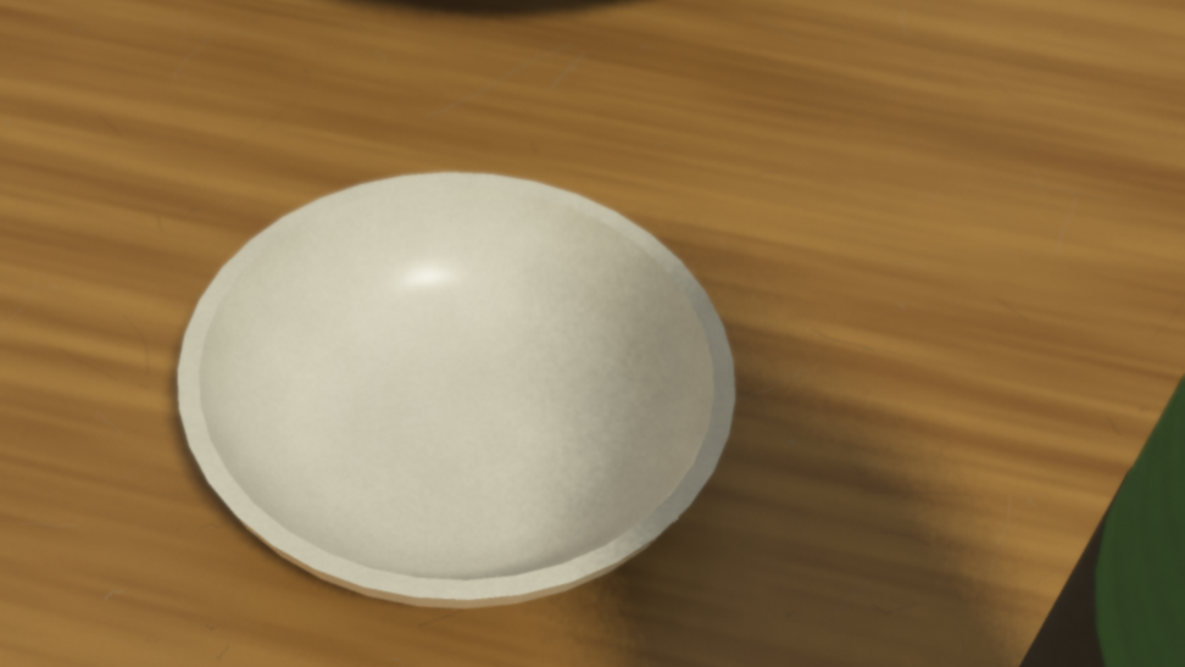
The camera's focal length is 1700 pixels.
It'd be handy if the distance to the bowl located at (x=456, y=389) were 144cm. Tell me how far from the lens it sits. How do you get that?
Physical size ≈ 7.9 cm
Opposite edges: (178, 390), (734, 390)
Size in the image = 734 - 178 = 556 px
Distance = focal length · physical size / size in the image = 1700 · 7.9 / 556 = 24.2 cm
